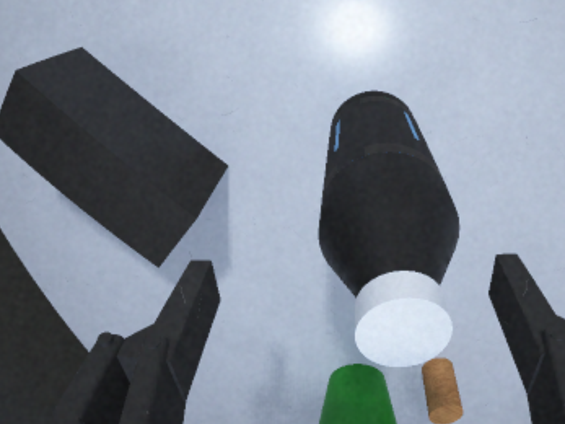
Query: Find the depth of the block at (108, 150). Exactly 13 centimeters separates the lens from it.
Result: 13 centimeters
